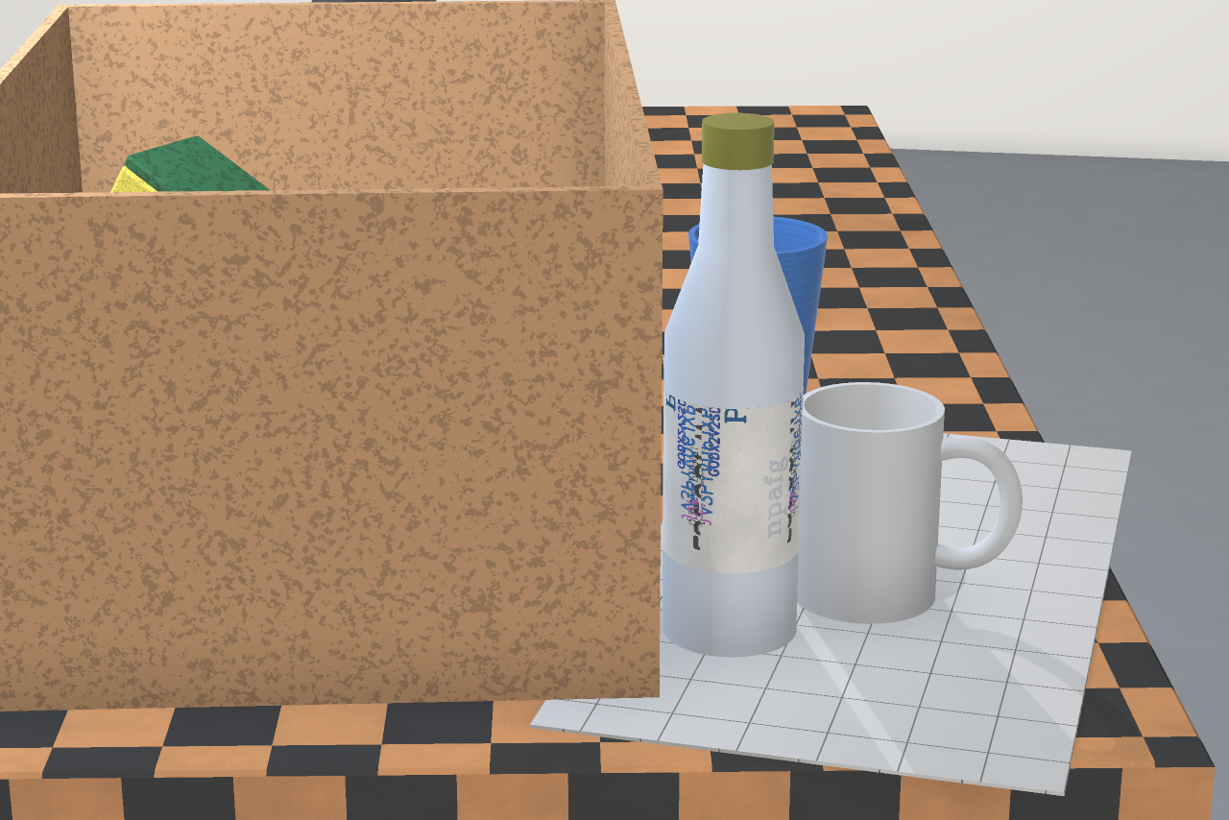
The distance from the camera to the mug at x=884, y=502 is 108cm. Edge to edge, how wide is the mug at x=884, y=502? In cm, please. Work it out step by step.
Depth ~ 108.0 cm, as given
Edge pixels: (800, 501), (1021, 507)
Apparent span = sqrt((1021 - 800)**2 + (507 - 501)**2) = 221 px
Focal length ~ 2430 px
Actual span = depth * apparent span / focal length = 108.0 * 221 / 2430 = 9.8 cm
